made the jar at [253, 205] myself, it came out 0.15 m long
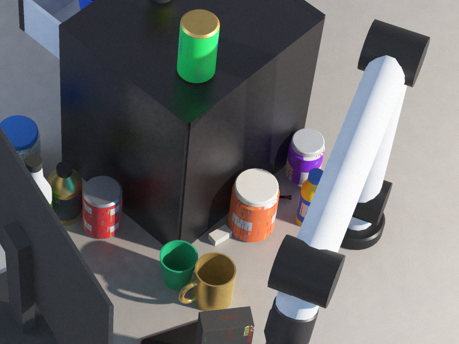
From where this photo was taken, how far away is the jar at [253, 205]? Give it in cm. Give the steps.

Real span ~ 15.0 cm (your figure)
Edge pixels: (249, 242), (258, 168)
Span in the image = sqrt((258 - 249)**2 + (242 - 168)**2) = 75 px
Focal length ~ 1480 px
Depth = focal length * real span / span in the image = 1480 * 15.0 / 75 = 296.0 cm
